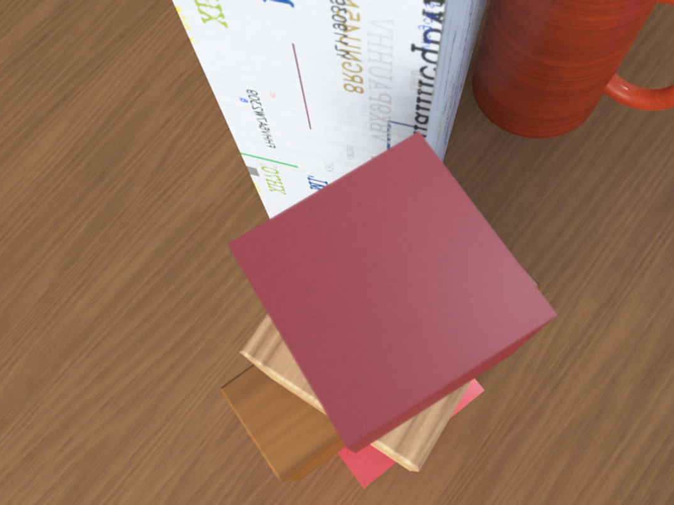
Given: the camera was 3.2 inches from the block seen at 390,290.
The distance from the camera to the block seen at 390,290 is 3.2 inches.
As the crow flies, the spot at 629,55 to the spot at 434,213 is 8.9 inches.
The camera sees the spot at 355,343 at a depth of 3.1 inches.
